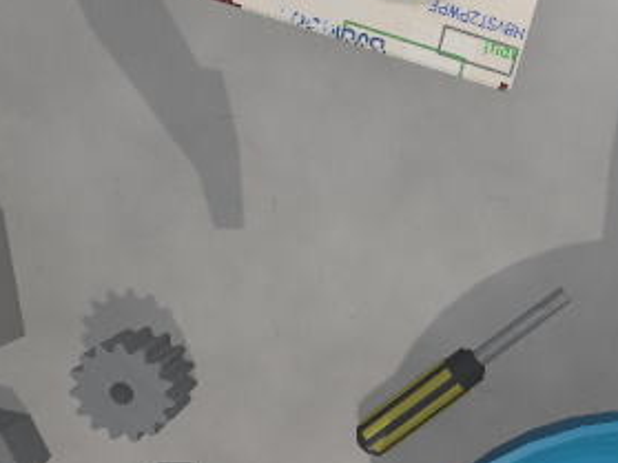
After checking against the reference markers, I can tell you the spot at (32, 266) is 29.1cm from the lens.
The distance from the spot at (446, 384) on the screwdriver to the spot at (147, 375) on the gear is 11.9cm.
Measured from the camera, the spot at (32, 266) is 29.1cm away.
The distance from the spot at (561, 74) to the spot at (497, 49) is 2.8cm.
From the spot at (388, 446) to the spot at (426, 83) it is 14.7cm.
